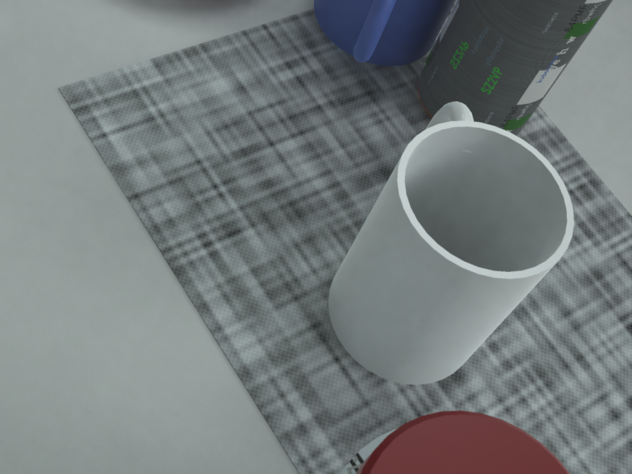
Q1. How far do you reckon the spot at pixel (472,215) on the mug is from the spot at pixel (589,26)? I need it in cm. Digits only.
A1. 11

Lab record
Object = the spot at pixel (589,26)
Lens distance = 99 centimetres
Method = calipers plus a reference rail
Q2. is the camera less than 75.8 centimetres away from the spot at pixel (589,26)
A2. No

